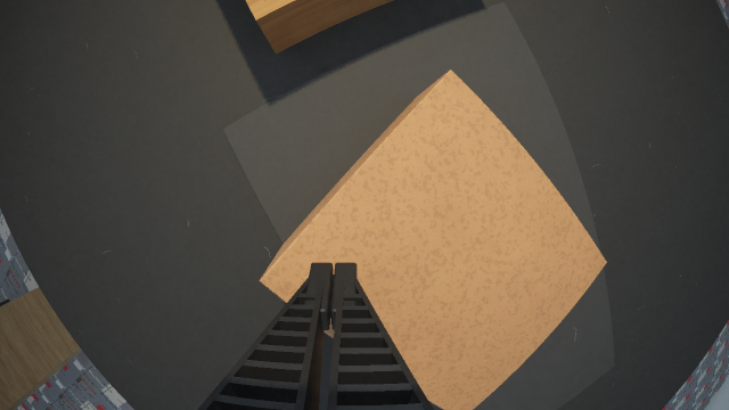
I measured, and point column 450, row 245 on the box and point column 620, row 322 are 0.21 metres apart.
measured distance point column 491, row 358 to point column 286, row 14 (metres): 0.17
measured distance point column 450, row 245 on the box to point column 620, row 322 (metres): 0.21
